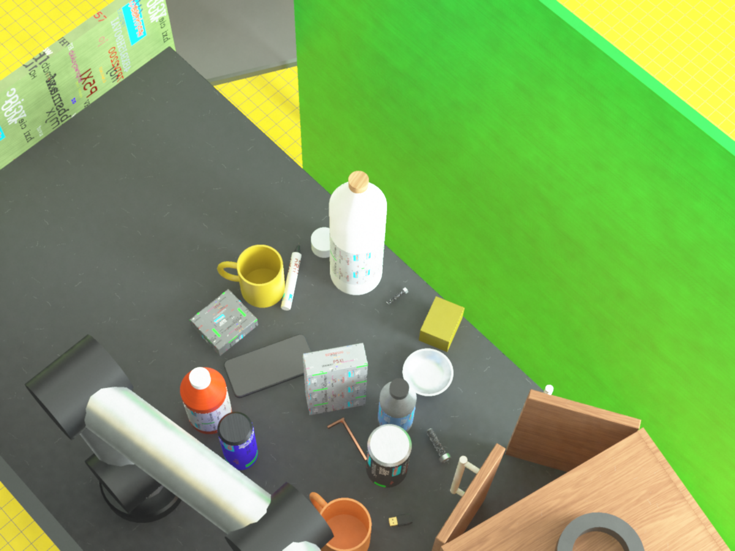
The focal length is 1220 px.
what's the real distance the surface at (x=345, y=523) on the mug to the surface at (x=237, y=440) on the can 23 centimetres
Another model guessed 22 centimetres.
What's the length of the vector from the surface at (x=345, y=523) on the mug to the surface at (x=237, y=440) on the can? 23 centimetres
